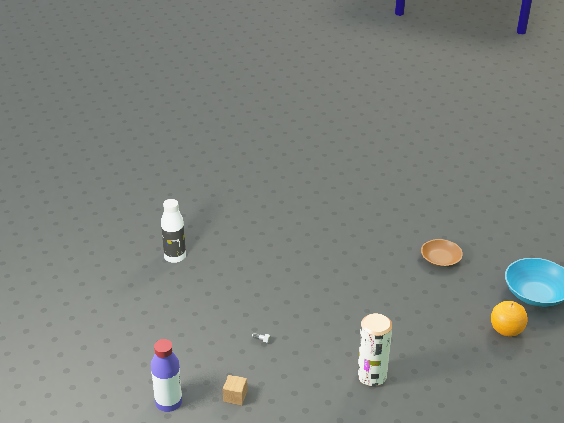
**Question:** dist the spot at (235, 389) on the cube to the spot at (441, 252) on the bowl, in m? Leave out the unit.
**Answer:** 0.59

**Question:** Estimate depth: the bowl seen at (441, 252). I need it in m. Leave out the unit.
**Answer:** 1.93

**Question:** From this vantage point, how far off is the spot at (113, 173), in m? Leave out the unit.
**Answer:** 2.17

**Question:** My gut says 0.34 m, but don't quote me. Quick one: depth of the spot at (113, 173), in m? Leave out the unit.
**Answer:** 2.17

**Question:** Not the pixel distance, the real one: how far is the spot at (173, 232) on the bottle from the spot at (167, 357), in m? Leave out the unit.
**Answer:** 0.39

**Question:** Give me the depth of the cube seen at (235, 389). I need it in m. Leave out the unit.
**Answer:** 1.58

